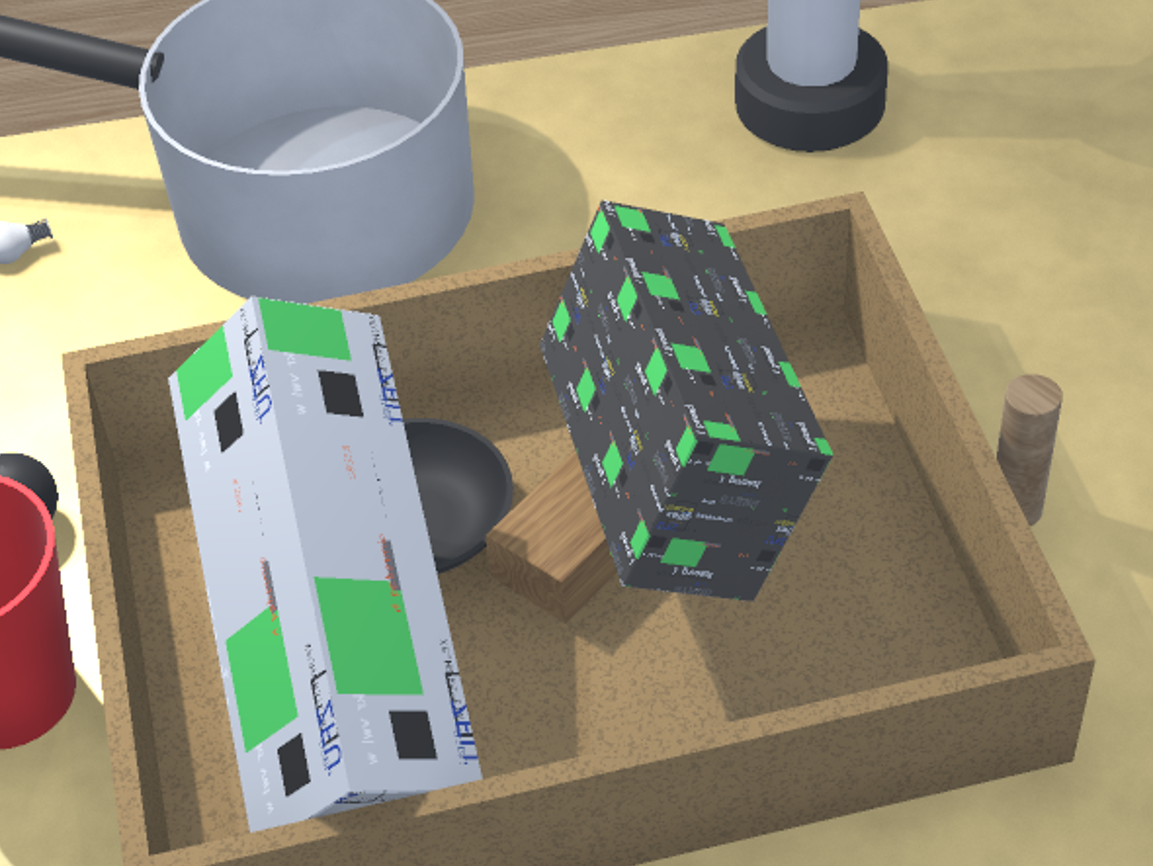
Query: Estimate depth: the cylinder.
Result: Approx. 989 mm
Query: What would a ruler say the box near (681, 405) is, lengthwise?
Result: Approx. 195 mm
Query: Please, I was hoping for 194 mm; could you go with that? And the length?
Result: Approx. 195 mm
